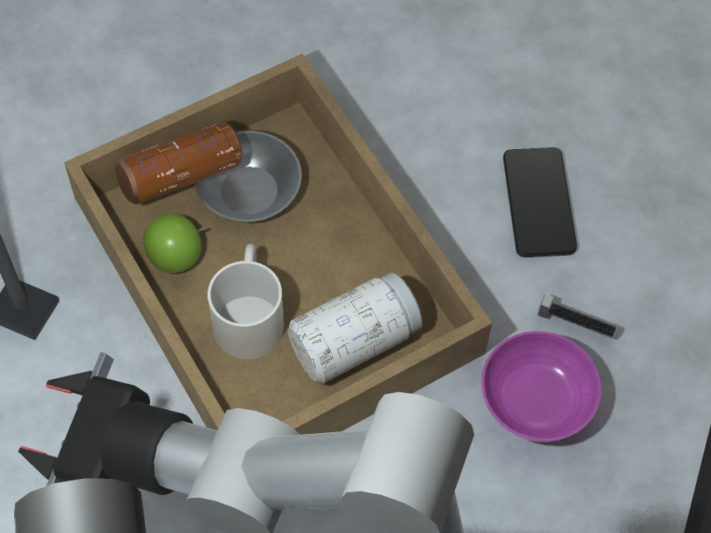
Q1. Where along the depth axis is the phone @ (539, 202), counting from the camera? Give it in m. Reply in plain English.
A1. The phone @ (539, 202) has a depth from the camera of 1.61 m.

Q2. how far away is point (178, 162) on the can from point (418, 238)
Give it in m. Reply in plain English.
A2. A straight line from point (178, 162) on the can to point (418, 238) would be 0.27 m long.

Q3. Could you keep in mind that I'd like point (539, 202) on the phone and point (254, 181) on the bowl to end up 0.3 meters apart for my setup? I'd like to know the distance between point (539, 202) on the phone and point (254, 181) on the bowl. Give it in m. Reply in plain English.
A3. The direct distance between point (539, 202) on the phone and point (254, 181) on the bowl works out to 0.33 m.

